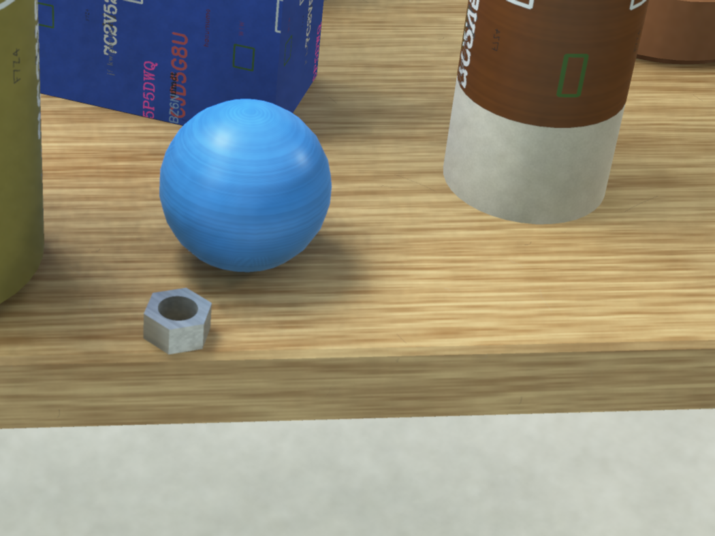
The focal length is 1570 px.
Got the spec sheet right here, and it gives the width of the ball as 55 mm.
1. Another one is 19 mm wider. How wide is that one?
74 mm
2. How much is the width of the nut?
approximately 21 mm
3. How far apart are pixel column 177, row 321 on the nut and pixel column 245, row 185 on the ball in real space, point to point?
approximately 47 mm
